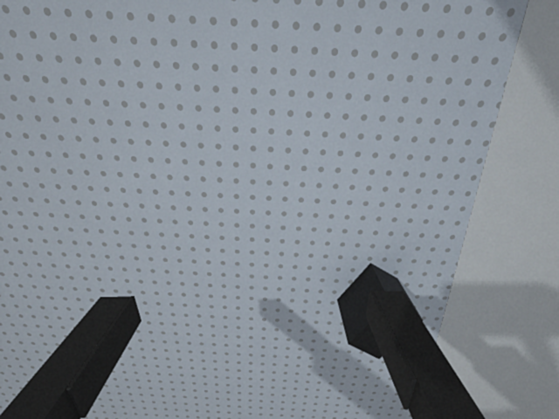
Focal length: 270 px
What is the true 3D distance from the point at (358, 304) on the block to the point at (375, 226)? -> Approximately 49 mm.
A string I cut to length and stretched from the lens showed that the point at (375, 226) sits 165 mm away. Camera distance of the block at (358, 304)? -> 165 mm from the camera.
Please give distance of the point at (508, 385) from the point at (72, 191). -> Straight line: 355 mm.
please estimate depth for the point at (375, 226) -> The depth is 165 mm.
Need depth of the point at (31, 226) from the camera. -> That's 170 mm.
